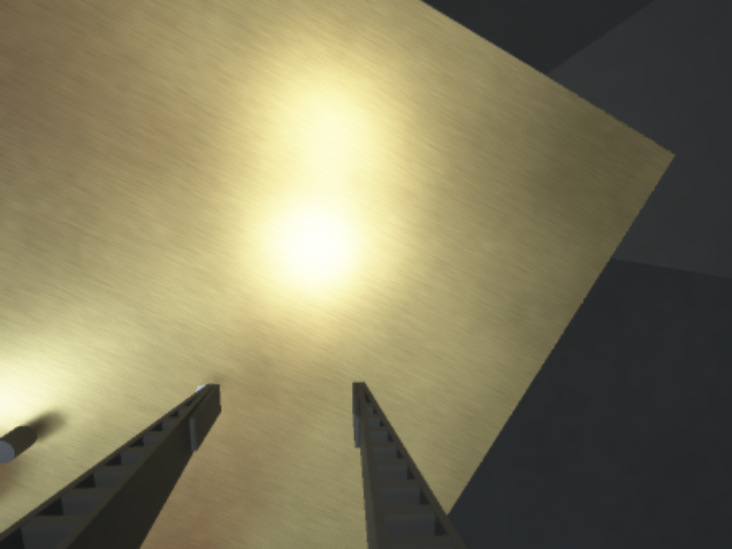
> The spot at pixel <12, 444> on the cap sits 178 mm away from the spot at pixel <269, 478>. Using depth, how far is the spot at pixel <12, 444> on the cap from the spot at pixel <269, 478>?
178 mm
